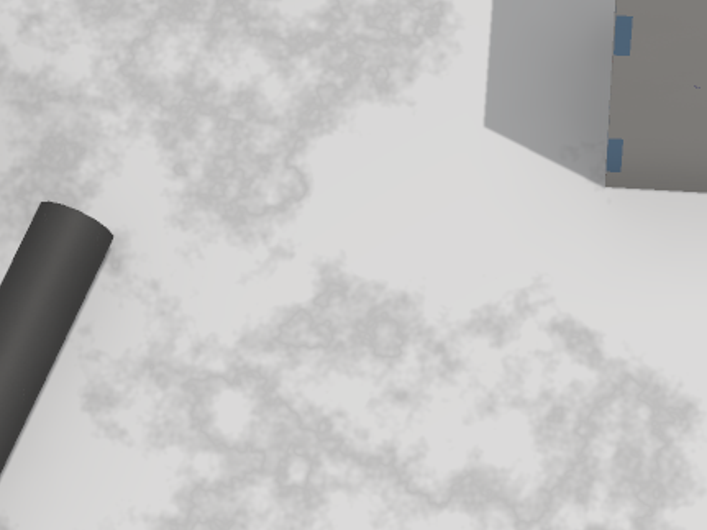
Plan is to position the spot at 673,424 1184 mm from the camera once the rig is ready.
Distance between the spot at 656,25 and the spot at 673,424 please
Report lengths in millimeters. 149 mm.
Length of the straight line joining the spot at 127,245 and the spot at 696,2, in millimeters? 222 mm.
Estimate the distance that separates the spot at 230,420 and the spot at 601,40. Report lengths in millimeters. 167 mm.
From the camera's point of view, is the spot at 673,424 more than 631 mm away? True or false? True.
